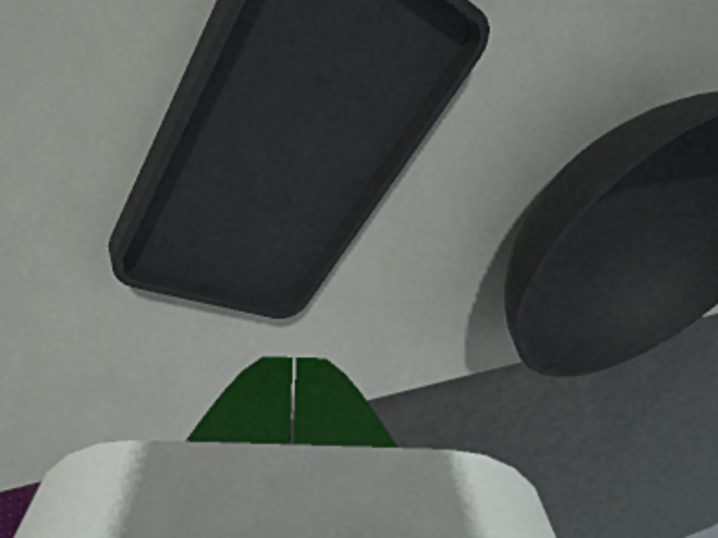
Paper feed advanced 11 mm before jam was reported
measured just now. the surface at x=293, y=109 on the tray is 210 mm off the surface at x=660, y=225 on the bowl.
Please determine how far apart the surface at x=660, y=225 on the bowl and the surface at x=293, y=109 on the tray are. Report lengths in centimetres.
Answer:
21 cm
